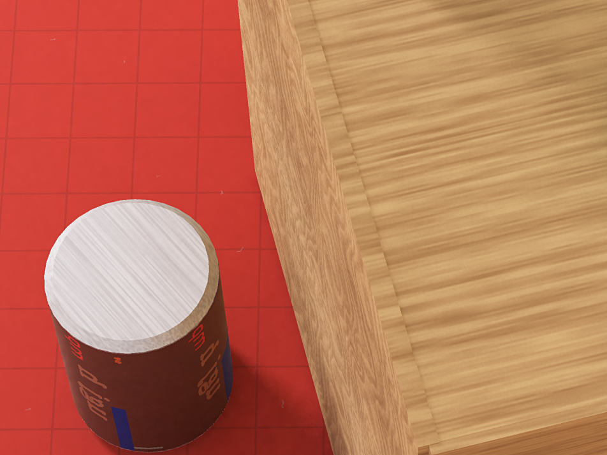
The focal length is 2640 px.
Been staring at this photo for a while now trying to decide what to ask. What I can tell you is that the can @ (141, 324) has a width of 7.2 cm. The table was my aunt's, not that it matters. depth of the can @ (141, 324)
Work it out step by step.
Physical span = 7.2 cm (as stated)
Opposite edges: (59, 346), (224, 305)
Span in the image = sqrt((224 - 59)**2 + (346 - 305)**2) = 170 px
Distance from the camera = focal length * physical span / span in the image = 2640 * 7.2 / 170 = 111.8 cm
